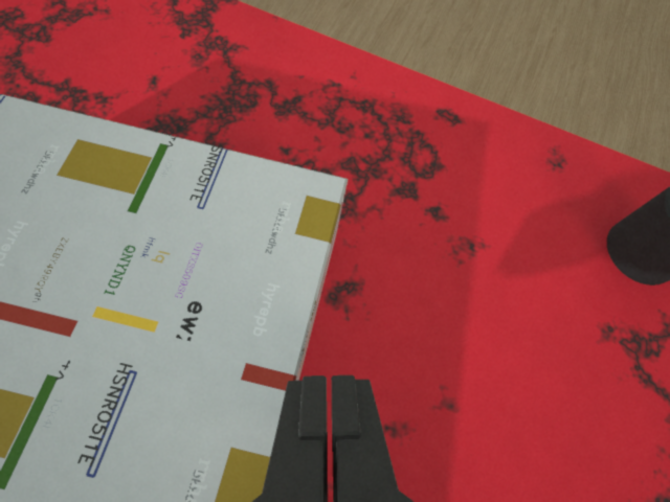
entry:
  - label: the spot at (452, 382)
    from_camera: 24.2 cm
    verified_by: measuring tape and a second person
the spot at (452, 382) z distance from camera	24.2 cm
